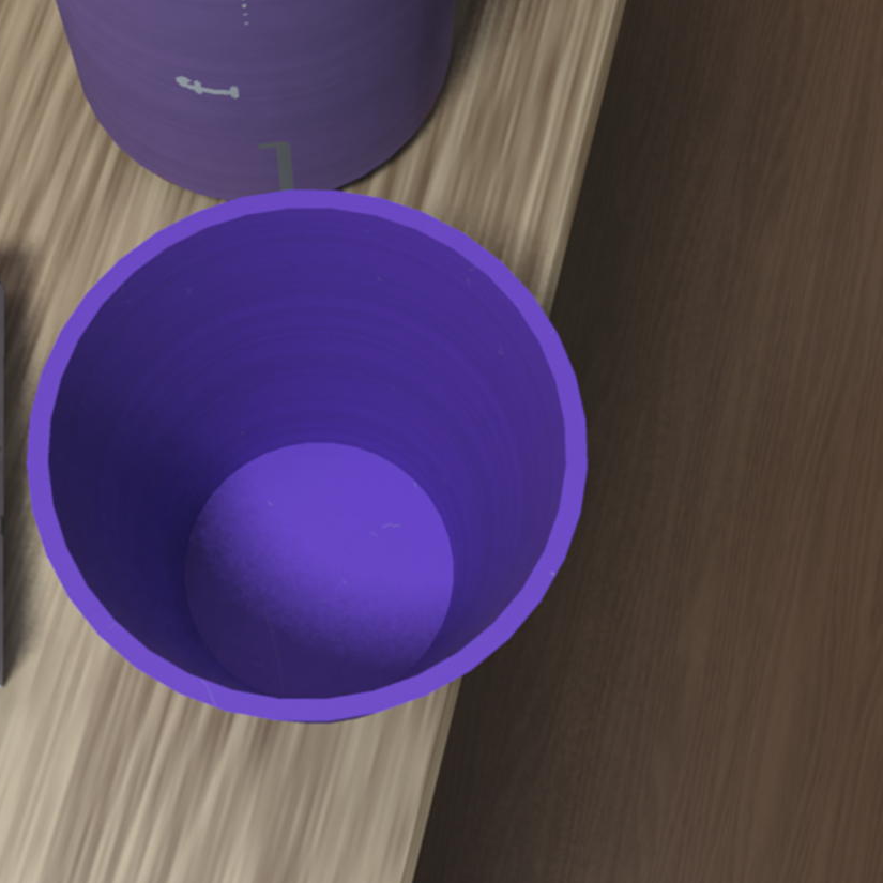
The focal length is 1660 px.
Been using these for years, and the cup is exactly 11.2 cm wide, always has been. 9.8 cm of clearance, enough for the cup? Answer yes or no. no
